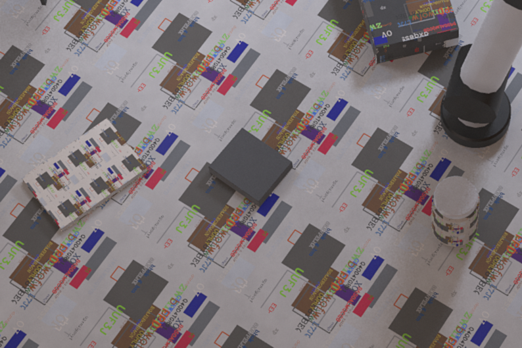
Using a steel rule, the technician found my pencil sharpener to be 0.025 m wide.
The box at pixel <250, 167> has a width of 0.12 m.
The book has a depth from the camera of 3.32 m.
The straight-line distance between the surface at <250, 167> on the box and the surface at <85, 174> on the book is 0.3 m.
